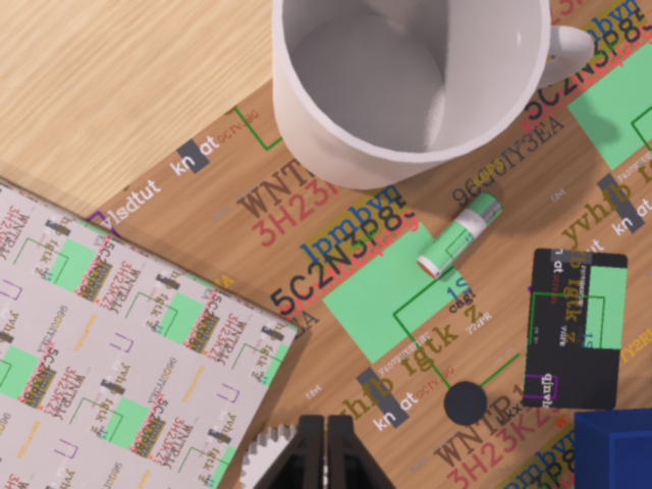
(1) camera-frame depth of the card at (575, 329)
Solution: It's roughly 26.6 cm from the lens.
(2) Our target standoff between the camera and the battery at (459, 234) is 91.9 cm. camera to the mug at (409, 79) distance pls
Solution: Looks like 25.1 cm.
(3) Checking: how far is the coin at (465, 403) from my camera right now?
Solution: The depth is 26 cm.
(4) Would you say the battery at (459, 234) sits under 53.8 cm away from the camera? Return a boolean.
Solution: True
